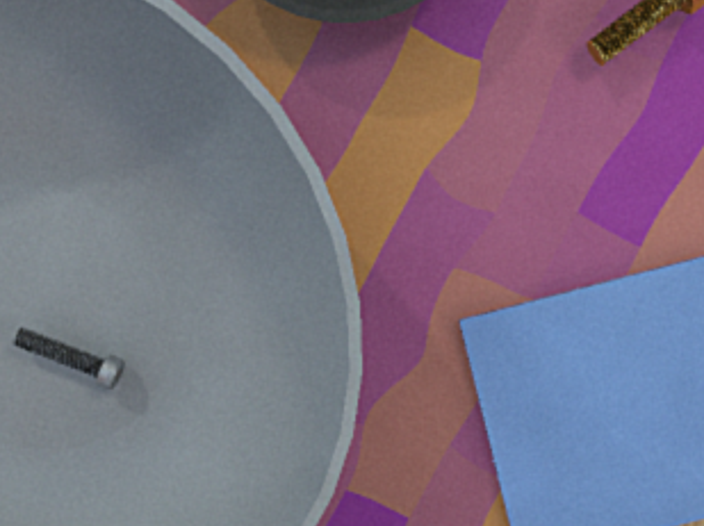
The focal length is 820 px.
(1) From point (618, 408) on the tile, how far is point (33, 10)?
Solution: 18.6 cm
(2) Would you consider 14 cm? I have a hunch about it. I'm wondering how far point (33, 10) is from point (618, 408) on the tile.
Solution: 18.6 cm
